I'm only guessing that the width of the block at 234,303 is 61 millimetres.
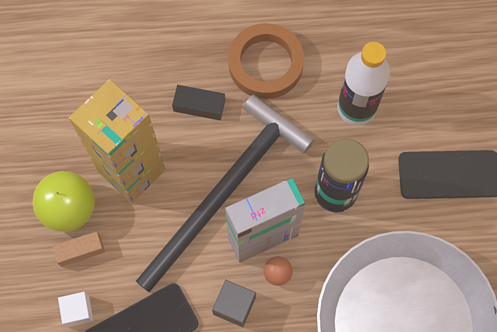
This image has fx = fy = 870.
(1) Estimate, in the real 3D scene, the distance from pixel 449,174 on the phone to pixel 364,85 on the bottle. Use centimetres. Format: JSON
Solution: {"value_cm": 20.3}
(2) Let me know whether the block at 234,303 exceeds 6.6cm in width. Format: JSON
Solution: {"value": false}
